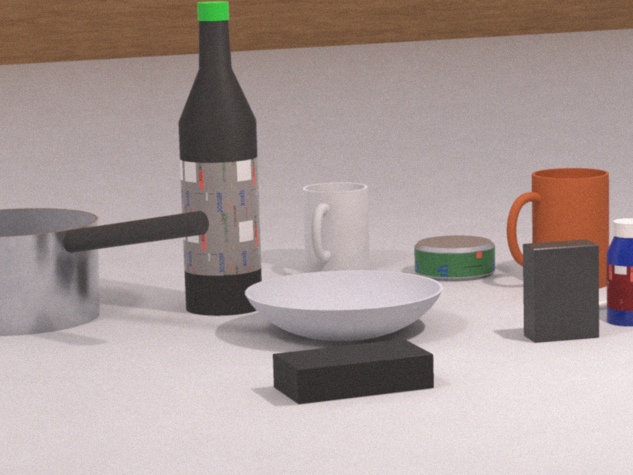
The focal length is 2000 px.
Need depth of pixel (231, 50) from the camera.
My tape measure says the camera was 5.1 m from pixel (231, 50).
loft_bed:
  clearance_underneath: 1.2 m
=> 5.1 m
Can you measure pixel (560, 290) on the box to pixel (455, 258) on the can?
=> 0.3 m
